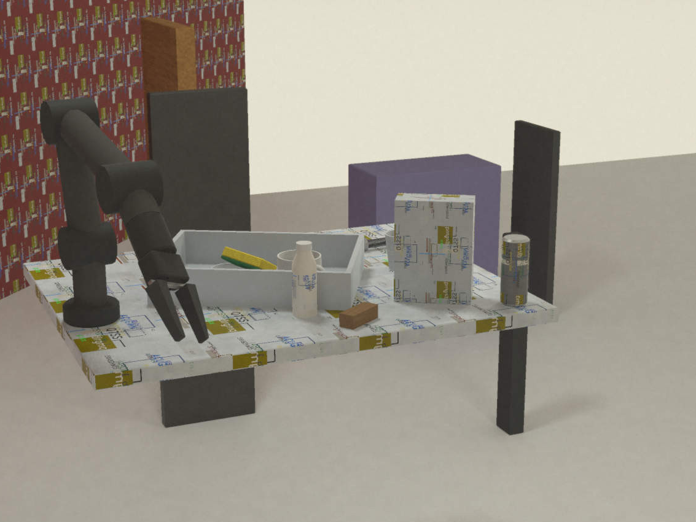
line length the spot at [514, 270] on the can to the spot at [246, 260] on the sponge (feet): 1.8
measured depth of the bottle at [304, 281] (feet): 7.6
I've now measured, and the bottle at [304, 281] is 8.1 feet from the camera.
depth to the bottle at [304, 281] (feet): 8.1
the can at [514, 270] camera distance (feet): 8.3
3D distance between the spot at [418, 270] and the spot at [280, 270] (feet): 0.9
